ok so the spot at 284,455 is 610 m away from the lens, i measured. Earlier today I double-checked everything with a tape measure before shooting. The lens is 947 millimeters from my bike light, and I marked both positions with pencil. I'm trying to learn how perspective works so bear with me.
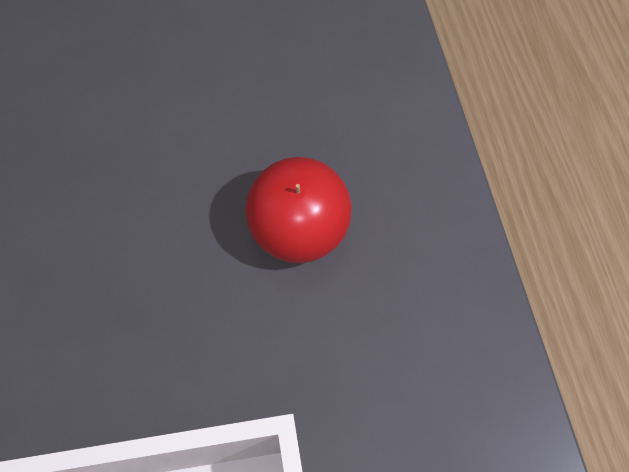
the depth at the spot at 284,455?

610 m can't be right. It looks like about 608 millimeters.

